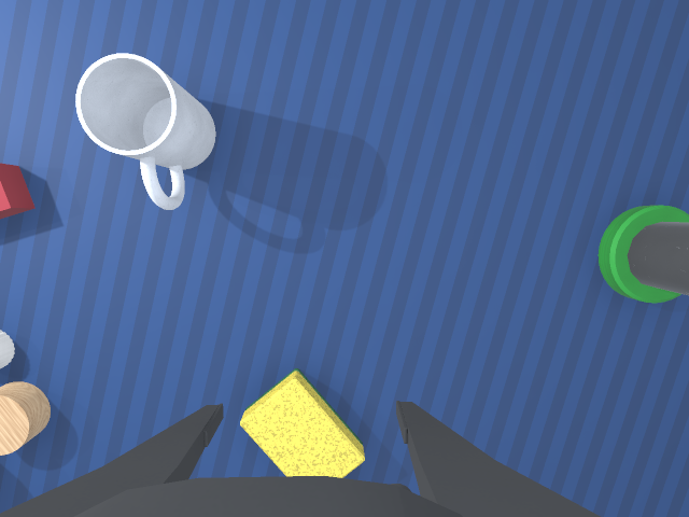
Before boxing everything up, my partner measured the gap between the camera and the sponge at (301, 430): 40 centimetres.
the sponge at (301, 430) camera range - 40 centimetres
